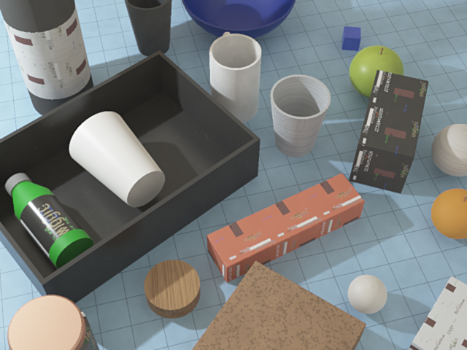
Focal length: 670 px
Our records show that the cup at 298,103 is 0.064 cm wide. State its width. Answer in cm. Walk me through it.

0.064 cm can't be right, so I'll go by the picture.
Depth: about 82.3 cm
Endpoints: (272, 115), (325, 115)
Span in pixels = 325 - 272 = 53 px
Actual span = depth * span in pixels / focal length = 82.3 * 53 / 670 = 6.5 cm
